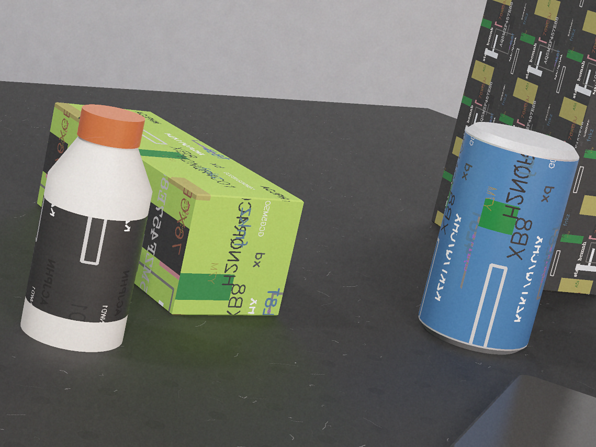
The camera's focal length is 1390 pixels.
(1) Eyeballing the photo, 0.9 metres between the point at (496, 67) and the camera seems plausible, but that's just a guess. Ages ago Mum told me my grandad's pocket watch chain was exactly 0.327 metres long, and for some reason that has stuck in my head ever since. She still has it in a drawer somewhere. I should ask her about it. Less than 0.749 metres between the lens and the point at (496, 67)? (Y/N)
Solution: N.
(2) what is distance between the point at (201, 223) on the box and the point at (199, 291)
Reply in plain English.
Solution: Roughly 0.039 metres in a straight line.
